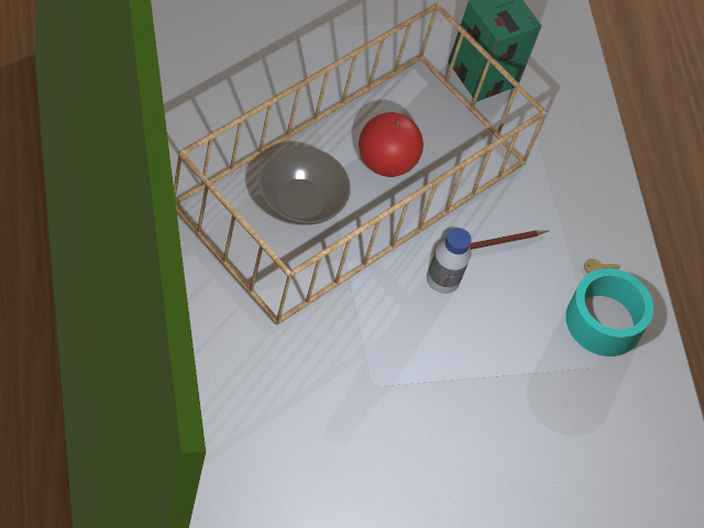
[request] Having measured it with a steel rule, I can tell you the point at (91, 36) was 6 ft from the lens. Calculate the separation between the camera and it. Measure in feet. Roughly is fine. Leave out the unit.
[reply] 6
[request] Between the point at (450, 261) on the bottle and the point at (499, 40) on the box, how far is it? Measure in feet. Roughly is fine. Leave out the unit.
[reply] 1
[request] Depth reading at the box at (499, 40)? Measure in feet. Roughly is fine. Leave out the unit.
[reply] 7
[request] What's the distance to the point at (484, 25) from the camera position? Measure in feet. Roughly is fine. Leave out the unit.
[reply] 7
